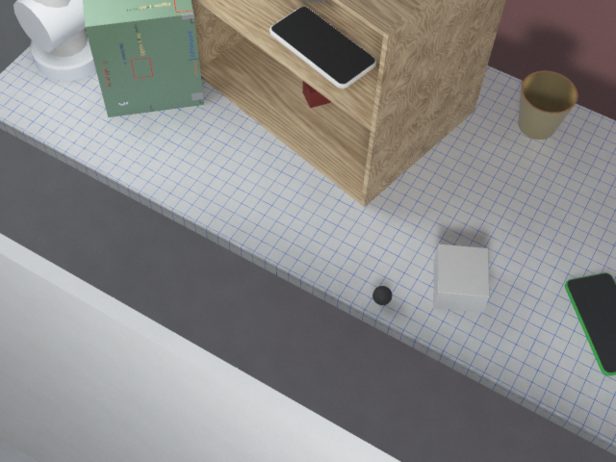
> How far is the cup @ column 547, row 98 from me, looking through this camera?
57.7 inches
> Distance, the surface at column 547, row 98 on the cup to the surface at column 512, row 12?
12.5 inches
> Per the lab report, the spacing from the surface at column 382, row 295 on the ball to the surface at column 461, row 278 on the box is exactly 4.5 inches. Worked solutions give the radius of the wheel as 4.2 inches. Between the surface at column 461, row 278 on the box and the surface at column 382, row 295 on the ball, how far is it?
4.5 inches
